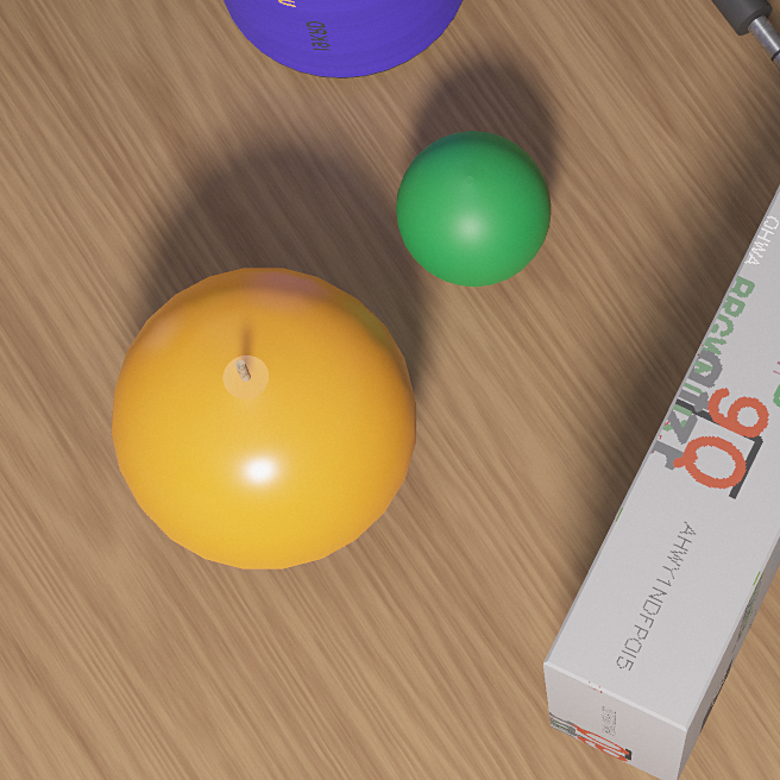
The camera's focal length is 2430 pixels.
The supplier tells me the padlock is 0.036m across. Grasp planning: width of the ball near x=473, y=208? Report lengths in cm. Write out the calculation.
Depth ~ 66.1 cm
Edge pixels: (418, 154), (528, 263)
Size in the image = sqrt((528 - 418)**2 + (263 - 154)**2) = 155 px
Actual size = depth * size in the image / focal length = 66.1 * 155 / 2430 = 4.2 cm
